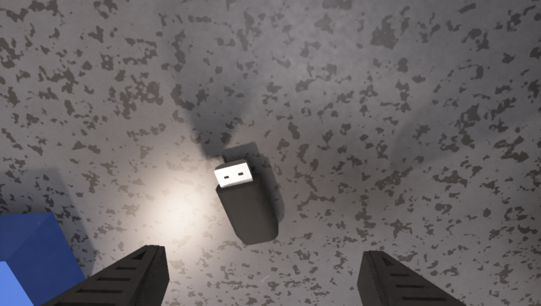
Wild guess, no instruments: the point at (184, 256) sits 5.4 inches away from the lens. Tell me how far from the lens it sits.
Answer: 6.7 inches
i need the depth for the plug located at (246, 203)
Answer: 5.5 inches
